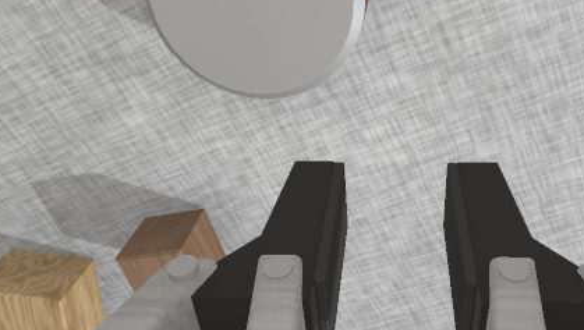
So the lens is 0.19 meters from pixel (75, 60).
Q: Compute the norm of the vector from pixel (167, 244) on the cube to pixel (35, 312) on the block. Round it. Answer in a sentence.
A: The 3D distance between pixel (167, 244) on the cube and pixel (35, 312) on the block comes to 0.07 meters.
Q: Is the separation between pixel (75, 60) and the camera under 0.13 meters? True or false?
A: False
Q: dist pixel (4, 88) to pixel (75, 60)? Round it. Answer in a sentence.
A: The 3D distance between pixel (4, 88) and pixel (75, 60) comes to 0.03 meters.
